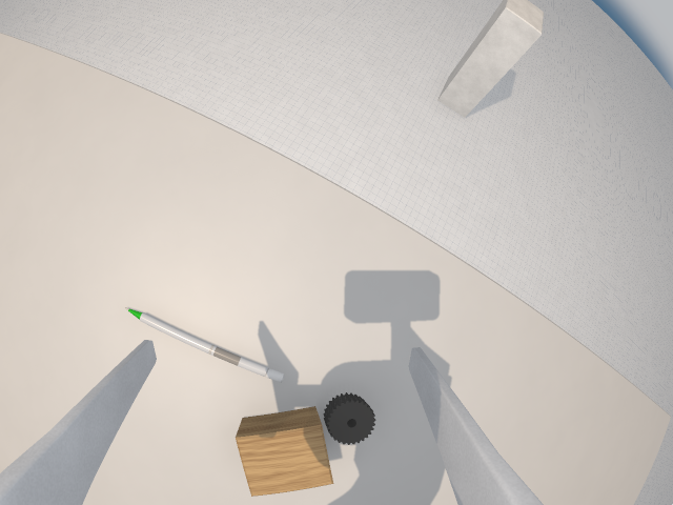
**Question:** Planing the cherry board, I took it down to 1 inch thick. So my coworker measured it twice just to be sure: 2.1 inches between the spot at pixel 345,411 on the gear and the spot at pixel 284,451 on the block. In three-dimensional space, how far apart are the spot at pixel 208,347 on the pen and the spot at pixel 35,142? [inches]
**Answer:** 11.4 inches

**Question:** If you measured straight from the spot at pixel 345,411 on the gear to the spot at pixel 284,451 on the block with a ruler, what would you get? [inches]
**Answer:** 2.1 inches

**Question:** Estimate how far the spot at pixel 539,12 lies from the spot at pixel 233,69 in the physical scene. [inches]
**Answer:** 50.7 inches

